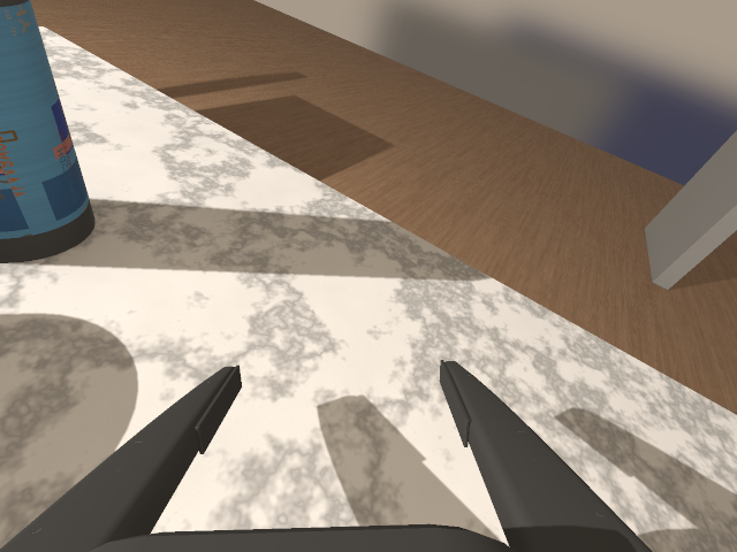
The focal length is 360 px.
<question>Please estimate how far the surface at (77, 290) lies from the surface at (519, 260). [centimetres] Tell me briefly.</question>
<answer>Around 174.9 centimeters.</answer>
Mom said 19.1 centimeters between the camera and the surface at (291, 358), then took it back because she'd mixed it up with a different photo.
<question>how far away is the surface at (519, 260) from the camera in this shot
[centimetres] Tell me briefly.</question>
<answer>It's about 169.5 centimeters away.</answer>
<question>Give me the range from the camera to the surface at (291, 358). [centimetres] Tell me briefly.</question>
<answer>Close to 17.6 centimeters.</answer>
